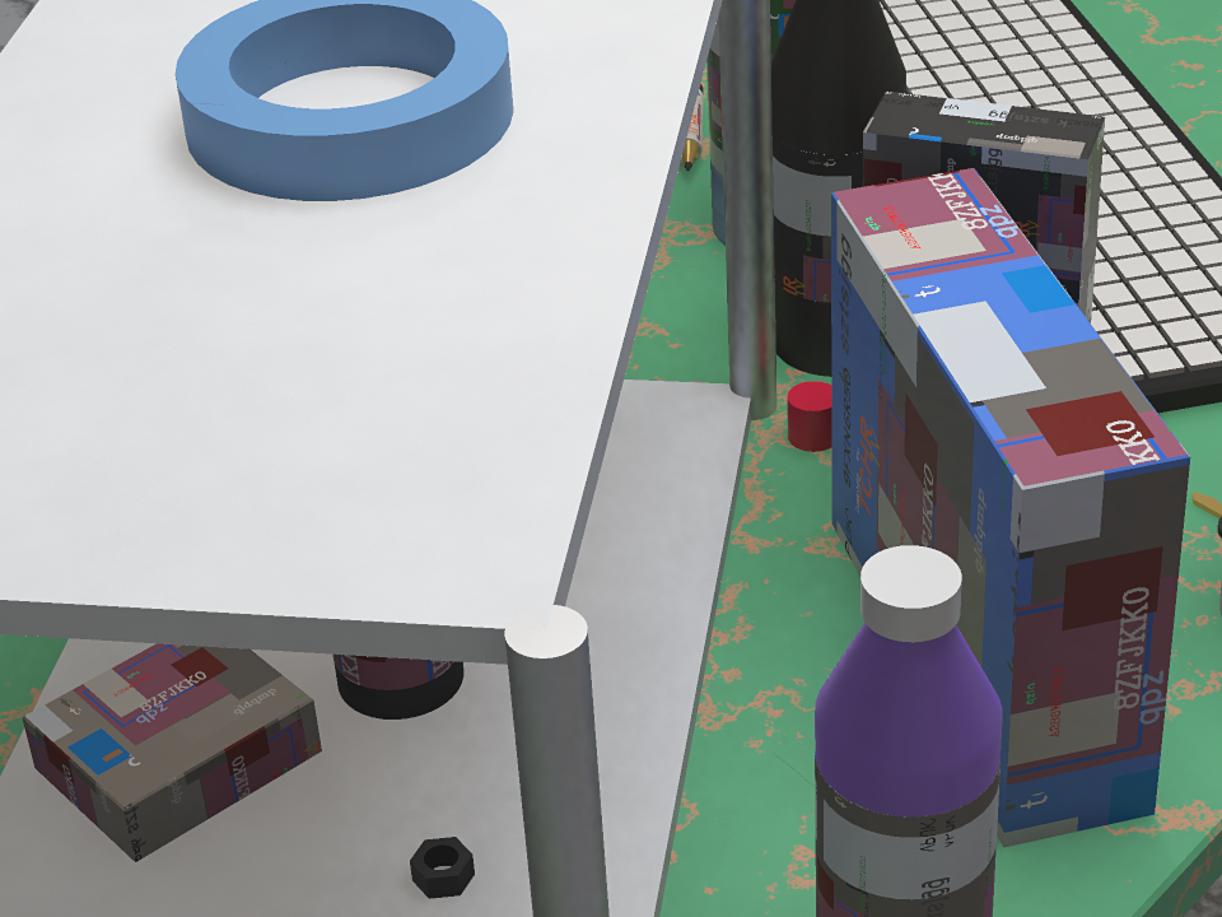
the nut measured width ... 2.1 cm
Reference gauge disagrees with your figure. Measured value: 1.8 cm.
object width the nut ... 1.8 cm
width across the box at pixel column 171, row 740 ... 7.5 cm
